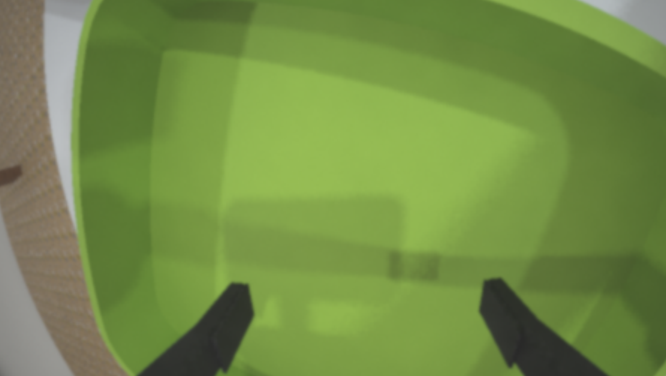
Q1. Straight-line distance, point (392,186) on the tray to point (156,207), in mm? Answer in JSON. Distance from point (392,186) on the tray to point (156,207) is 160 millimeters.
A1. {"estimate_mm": 160}

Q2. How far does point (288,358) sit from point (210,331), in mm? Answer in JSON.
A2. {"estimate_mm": 123}

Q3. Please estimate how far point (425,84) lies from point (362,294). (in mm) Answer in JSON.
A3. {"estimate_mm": 111}

